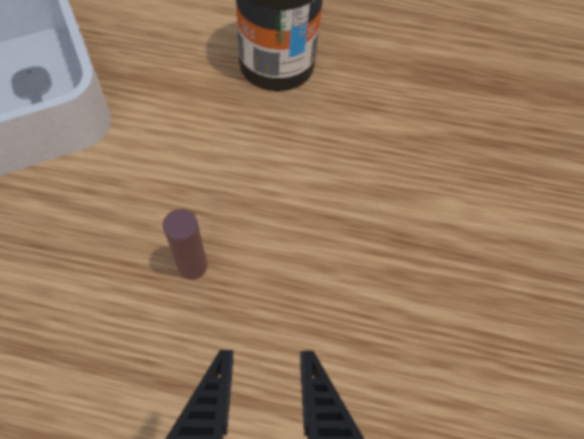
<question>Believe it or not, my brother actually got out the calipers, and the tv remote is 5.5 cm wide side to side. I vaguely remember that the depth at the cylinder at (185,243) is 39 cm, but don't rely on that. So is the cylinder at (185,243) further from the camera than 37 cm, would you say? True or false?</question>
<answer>false</answer>
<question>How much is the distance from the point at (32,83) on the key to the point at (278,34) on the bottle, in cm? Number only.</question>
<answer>18</answer>
